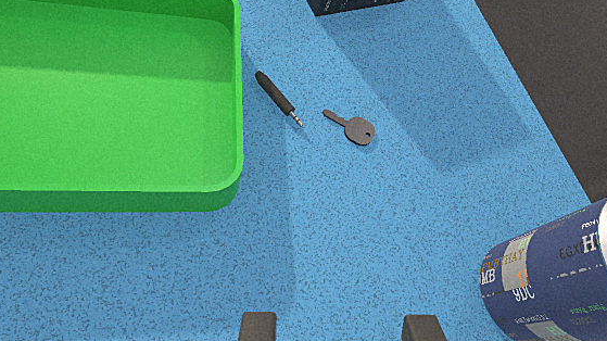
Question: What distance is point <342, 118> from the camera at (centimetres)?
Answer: Around 33.1 cm.

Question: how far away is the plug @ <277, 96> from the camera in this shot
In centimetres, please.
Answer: Roughly 31.9 cm.

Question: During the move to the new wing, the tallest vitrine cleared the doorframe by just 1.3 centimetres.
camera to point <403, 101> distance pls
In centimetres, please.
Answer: I'd estimate 35.5 cm.

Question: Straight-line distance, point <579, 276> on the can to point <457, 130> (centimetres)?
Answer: ~16.4 cm

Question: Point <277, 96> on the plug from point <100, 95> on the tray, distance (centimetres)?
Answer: They're about 12.2 cm apart.

